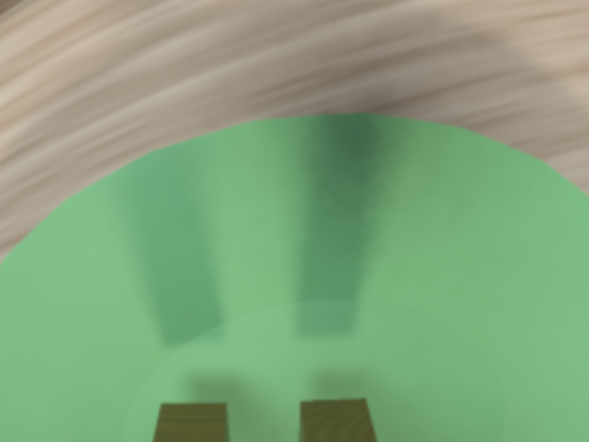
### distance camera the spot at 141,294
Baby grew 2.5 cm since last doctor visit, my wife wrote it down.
That's 9 cm.

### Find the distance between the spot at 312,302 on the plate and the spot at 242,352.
~2 cm

